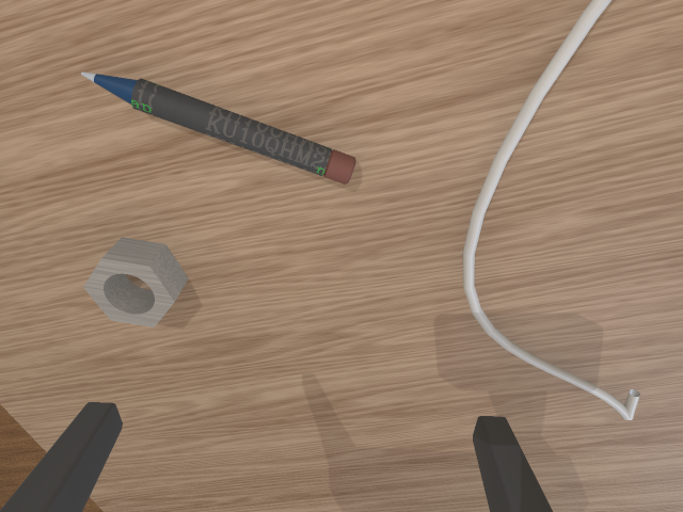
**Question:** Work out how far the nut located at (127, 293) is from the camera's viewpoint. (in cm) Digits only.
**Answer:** 22.9

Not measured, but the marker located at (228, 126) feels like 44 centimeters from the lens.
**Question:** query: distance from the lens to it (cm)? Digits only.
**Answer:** 17.7

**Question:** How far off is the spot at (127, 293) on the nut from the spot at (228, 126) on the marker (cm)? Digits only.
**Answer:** 11.2

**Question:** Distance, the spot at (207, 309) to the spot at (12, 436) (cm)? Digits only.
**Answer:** 165

